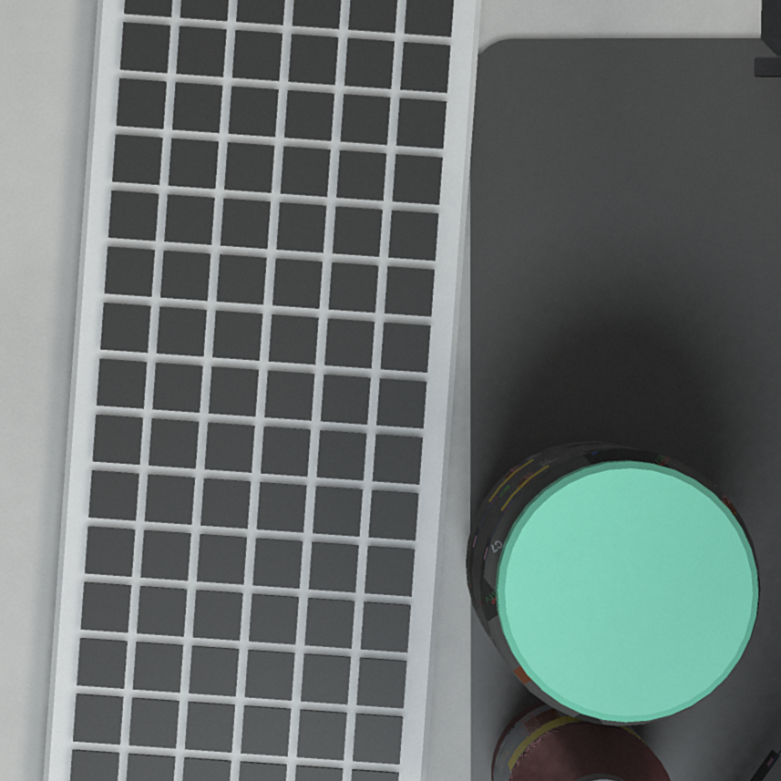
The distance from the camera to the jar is 33.2 inches.
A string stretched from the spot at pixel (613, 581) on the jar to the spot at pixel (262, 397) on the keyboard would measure 6.7 inches.
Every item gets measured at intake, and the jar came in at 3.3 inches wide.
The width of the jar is 3.3 inches.
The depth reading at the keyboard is 38 inches.
